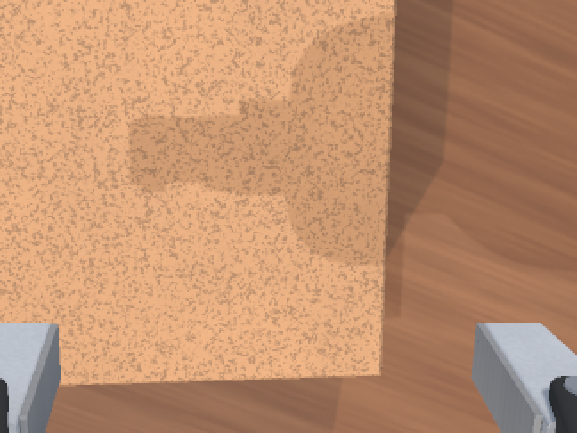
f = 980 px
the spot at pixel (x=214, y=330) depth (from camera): 25.2 centimeters
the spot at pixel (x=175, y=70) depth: 23 centimeters
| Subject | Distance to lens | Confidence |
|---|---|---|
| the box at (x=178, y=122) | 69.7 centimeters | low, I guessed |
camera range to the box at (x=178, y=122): 23.4 centimeters
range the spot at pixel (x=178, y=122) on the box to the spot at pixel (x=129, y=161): 1.6 centimeters
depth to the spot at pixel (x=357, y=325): 25.6 centimeters
